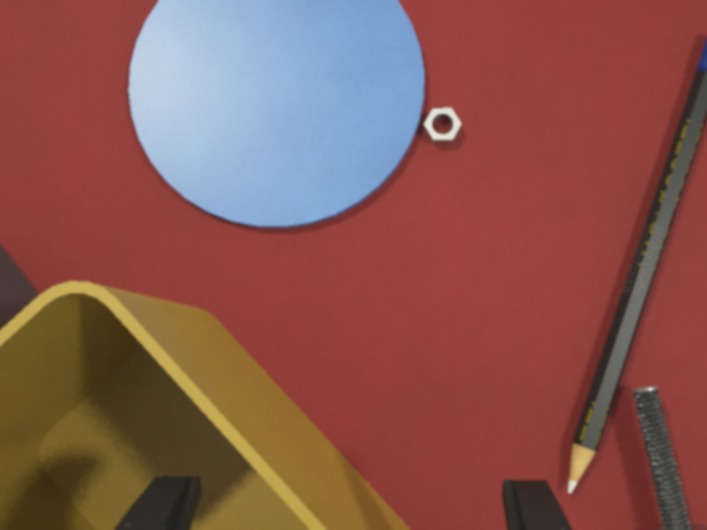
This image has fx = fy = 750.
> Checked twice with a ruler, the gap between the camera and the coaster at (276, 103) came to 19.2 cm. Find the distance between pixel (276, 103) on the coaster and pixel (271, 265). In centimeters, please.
4.1 cm
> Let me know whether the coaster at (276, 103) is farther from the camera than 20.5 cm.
no
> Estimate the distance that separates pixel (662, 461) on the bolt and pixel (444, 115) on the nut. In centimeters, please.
9.8 cm
